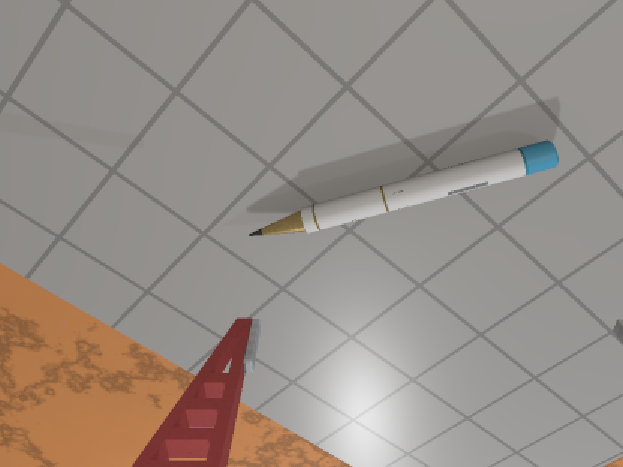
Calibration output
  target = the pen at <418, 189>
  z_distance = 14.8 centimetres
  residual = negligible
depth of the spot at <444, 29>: 12.8 centimetres
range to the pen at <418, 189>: 14.8 centimetres
